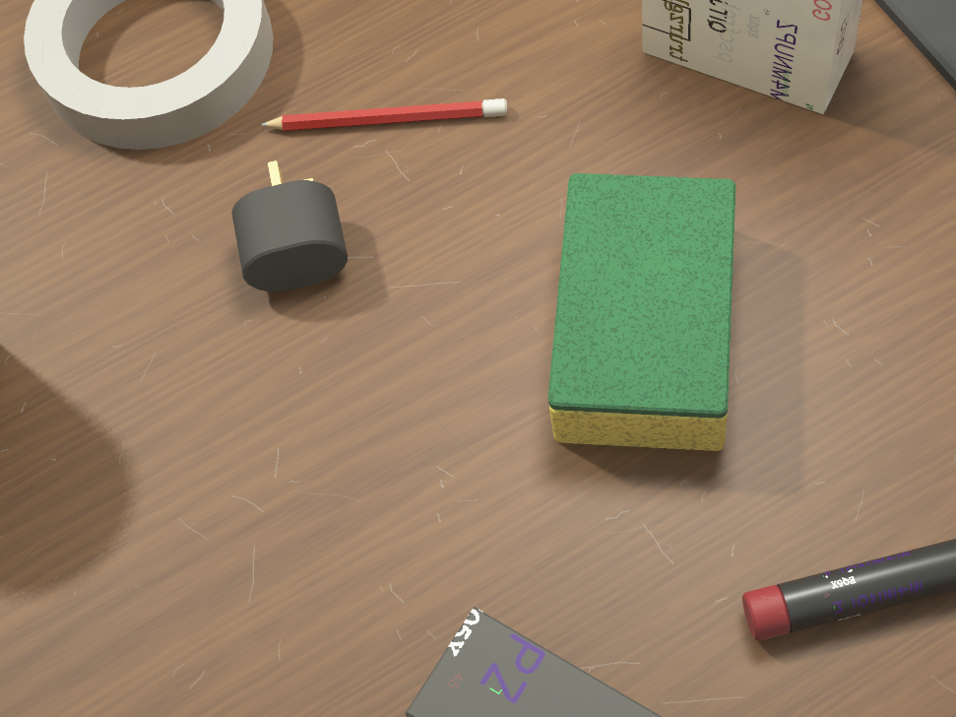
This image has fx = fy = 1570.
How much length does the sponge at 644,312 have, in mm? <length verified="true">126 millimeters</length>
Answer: 126
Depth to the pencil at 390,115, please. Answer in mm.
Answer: 799
